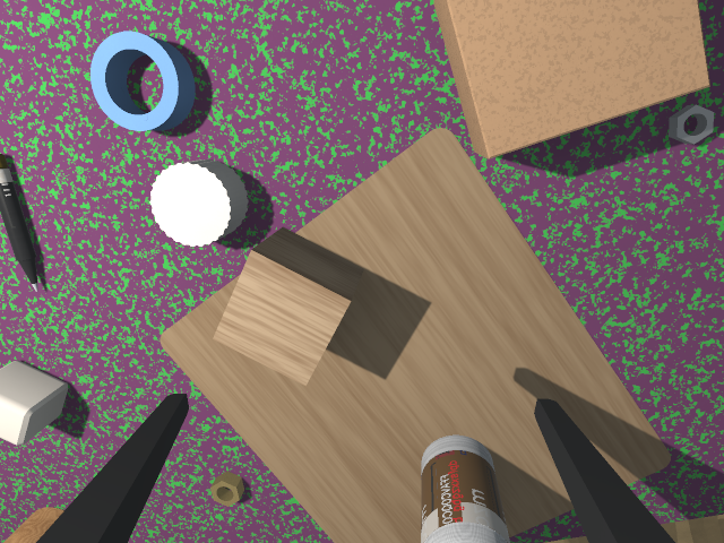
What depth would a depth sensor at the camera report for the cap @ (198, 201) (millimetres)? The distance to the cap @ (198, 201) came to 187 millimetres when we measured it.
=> 187
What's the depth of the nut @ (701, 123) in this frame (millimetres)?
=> 172
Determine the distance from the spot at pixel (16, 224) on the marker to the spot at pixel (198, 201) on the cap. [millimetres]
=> 97
